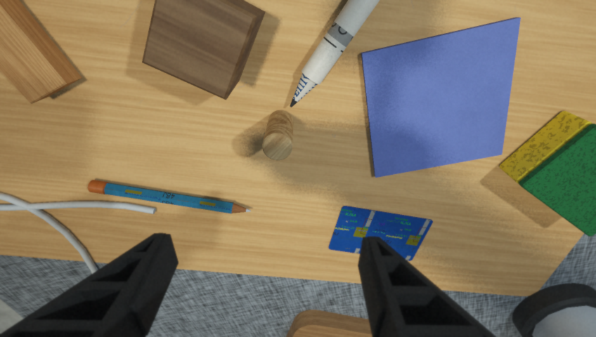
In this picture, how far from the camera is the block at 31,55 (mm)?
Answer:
185 mm
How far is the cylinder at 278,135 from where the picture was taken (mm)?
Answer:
184 mm
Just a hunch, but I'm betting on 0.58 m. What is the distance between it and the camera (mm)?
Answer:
184 mm
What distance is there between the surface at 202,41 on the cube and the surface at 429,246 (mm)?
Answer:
264 mm
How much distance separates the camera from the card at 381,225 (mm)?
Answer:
276 mm
